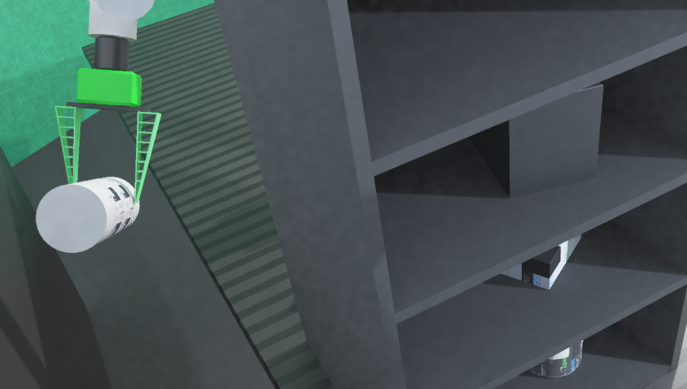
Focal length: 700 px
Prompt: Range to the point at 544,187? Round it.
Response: 25 in

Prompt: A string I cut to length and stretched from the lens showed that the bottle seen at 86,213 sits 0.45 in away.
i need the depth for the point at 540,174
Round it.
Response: 25 in

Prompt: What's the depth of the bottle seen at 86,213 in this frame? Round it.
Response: It looks closer to 30 in, so I'd double-check that 0.45 in.

